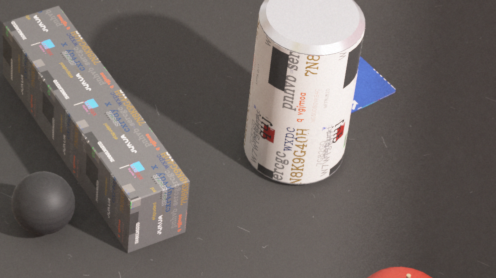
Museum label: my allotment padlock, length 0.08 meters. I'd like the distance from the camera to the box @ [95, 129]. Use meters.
1.29 meters
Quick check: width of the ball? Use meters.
0.04 meters
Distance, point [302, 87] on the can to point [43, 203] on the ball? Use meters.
0.18 meters
